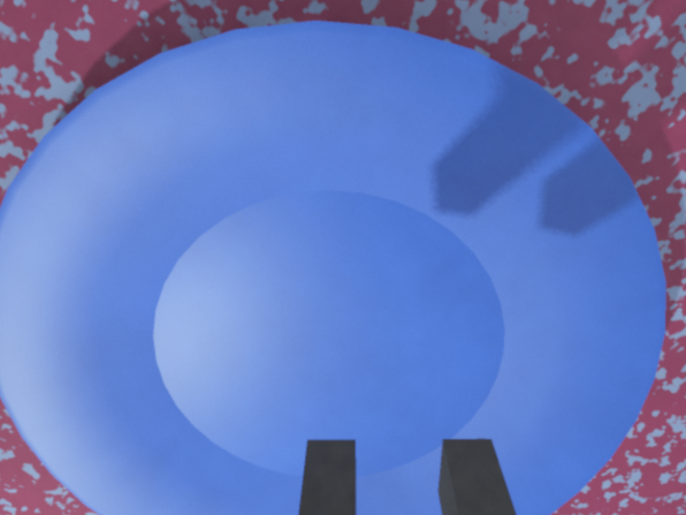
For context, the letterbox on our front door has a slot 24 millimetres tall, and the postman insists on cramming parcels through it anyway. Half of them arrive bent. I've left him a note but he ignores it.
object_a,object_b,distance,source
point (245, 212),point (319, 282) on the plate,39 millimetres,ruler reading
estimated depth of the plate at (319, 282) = 186 millimetres
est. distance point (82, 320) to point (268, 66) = 120 millimetres
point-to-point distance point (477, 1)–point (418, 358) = 135 millimetres
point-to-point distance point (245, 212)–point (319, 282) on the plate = 39 millimetres
